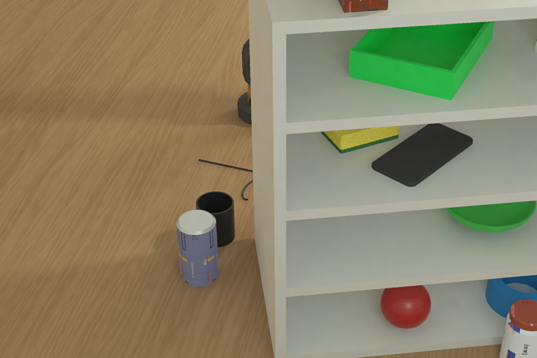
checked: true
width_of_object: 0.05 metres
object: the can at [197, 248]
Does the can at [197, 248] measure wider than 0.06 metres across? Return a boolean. false
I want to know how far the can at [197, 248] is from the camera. It's 1.17 metres away.
